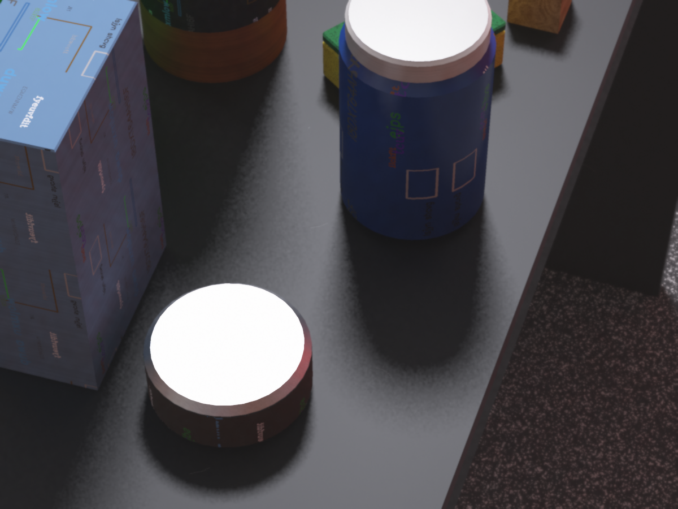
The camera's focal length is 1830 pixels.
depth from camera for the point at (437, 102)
0.923 m.
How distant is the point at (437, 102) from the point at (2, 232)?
0.227 m.
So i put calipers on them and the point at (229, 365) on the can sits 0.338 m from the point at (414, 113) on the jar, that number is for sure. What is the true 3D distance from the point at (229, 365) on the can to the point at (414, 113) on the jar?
0.338 m.
